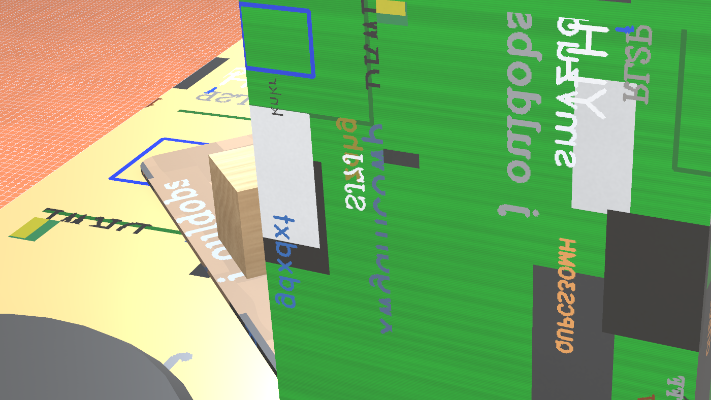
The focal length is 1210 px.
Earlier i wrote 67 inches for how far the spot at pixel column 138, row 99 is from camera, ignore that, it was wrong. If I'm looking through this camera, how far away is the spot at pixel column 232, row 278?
16.7 inches
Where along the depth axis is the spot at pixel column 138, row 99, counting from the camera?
87.9 inches
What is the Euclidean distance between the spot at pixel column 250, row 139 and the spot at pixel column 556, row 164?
12.2 inches
